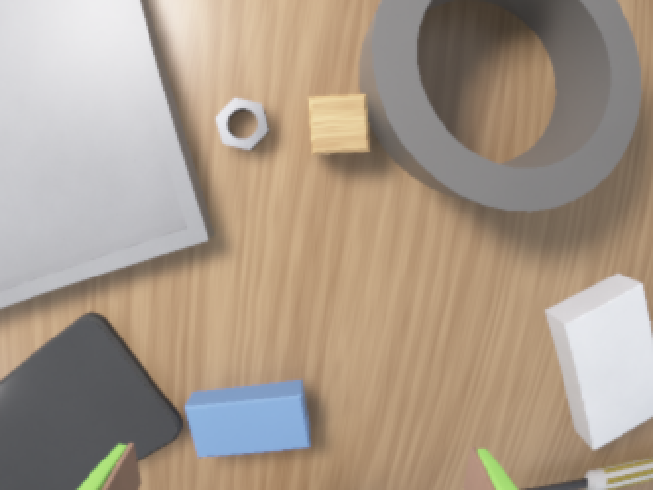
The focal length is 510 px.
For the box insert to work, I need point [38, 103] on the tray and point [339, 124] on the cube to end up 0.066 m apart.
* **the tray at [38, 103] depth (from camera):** 0.204 m
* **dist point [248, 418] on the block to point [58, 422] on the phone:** 0.103 m
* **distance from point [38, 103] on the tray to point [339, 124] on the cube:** 0.138 m
